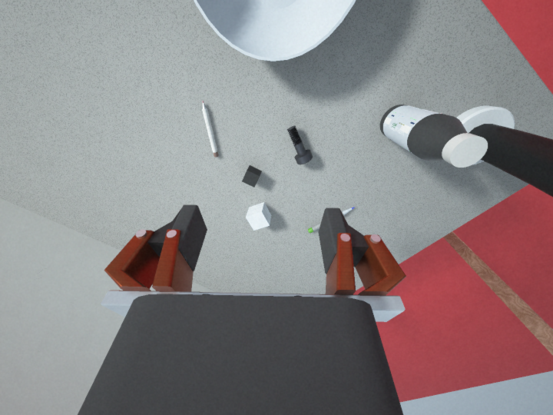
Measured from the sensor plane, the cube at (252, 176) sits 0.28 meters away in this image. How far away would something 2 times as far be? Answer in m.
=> That would be 0.56 meters.
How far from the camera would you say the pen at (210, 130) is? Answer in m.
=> 0.263 meters from the camera.
